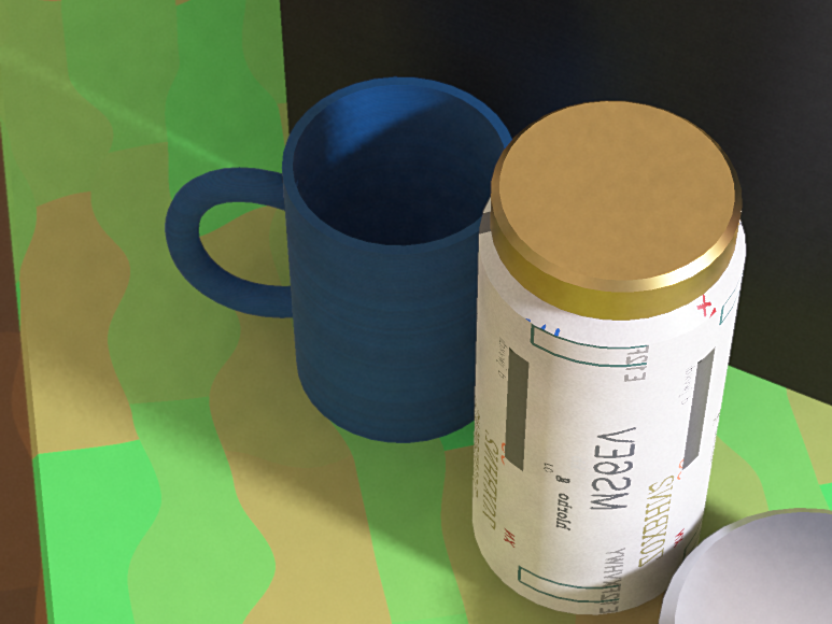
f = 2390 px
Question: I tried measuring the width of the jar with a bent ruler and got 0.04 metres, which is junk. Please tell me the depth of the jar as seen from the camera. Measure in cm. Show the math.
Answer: True size: about 6.4 cm
Edges: (476, 354), (726, 360)
Size in the image = sqrt((726 - 476)^2 + (360 - 354)^2) = 250 px
Depth = focal length * true size / size in the image = 2390 * 6.4 / 250 = 61.2 cm
